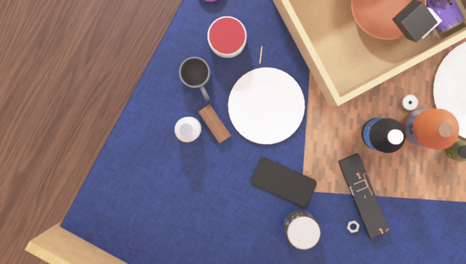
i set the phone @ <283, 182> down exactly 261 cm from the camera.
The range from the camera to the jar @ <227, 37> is 247 cm.
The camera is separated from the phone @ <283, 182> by 261 cm.
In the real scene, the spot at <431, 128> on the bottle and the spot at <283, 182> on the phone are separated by 42 cm, point to point.
